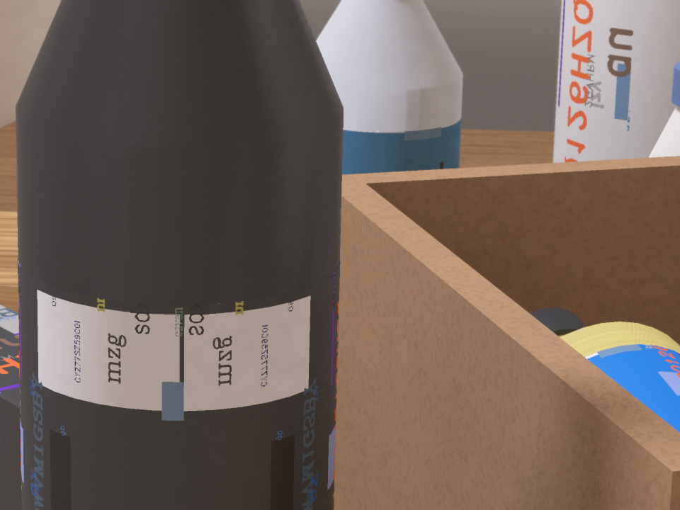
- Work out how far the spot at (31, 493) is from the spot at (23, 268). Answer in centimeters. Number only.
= 5.4
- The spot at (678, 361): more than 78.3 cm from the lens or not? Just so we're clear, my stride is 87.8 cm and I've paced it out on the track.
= Nope
